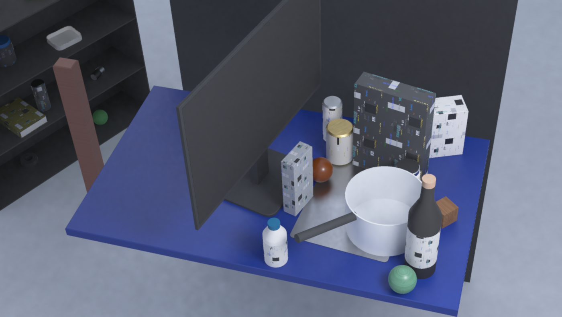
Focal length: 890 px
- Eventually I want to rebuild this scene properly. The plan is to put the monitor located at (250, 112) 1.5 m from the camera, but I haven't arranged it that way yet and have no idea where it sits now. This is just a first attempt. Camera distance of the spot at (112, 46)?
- 3.91 m.
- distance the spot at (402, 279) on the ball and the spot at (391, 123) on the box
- 0.41 m.
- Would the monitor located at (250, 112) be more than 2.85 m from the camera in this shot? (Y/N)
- N.
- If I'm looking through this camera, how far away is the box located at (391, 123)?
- 2.23 m.
